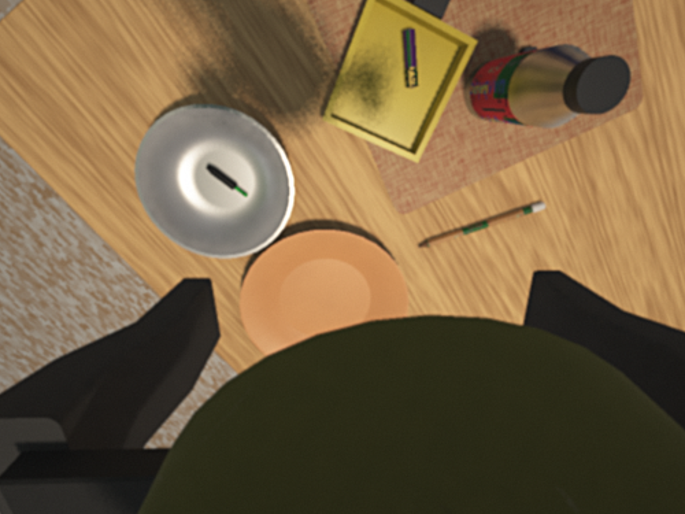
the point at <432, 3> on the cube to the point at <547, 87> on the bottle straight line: 124 mm
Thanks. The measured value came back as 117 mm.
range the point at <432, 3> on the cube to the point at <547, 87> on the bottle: 117 mm
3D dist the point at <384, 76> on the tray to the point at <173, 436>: 1765 mm
